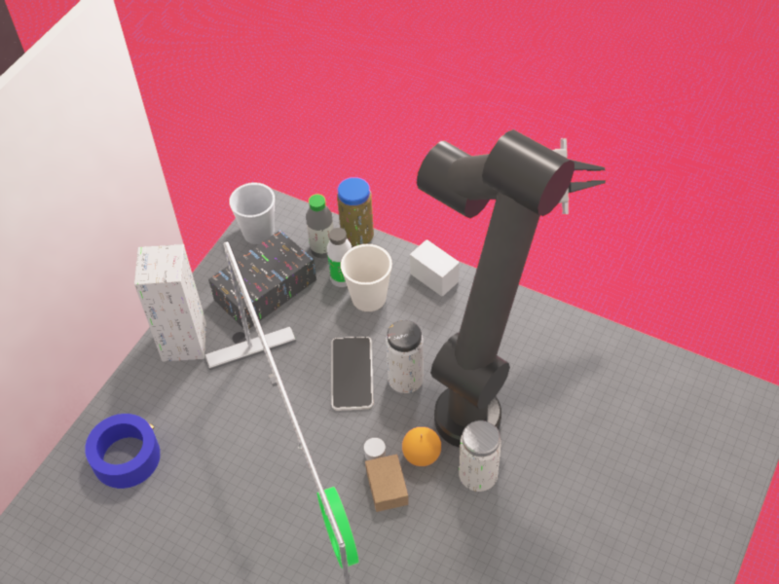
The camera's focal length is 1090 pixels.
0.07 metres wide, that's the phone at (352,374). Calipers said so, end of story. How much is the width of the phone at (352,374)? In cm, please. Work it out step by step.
Physical size ≈ 7.0 cm (as stated)
Answer: 7.0 cm
